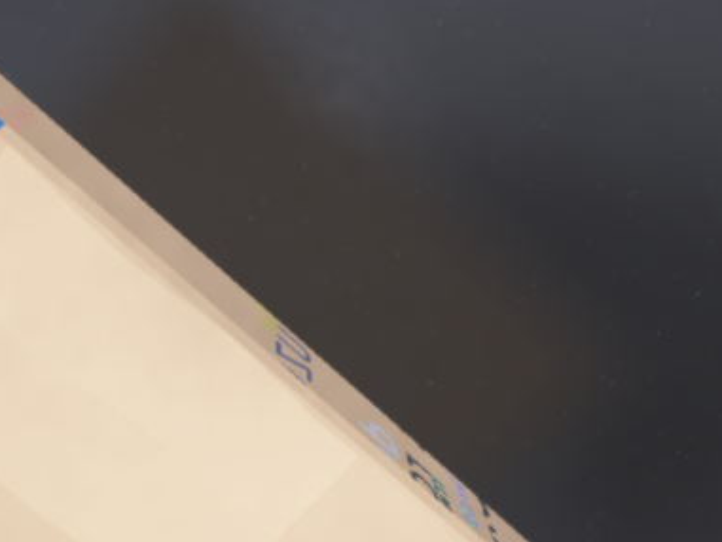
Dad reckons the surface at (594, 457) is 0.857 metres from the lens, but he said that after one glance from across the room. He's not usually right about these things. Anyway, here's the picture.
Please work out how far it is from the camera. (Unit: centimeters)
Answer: ~107.9 cm
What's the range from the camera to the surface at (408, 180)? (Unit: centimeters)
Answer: ~95.4 cm
